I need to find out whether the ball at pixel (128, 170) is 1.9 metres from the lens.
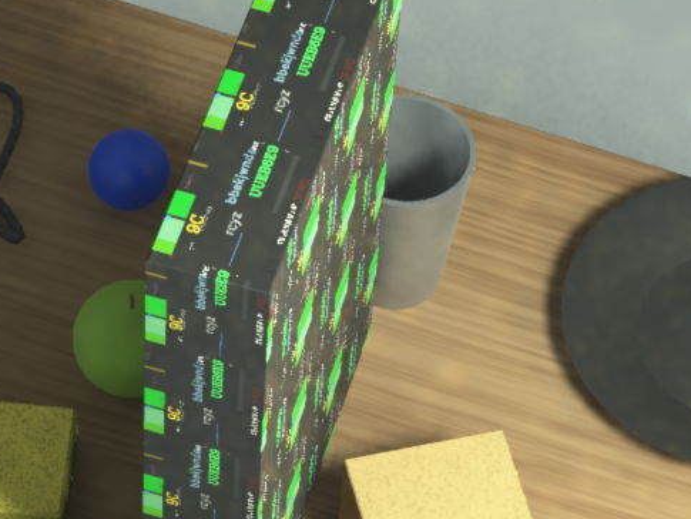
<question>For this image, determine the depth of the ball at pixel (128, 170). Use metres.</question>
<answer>1.94</answer>
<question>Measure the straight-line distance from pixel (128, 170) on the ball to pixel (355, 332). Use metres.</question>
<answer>0.16</answer>
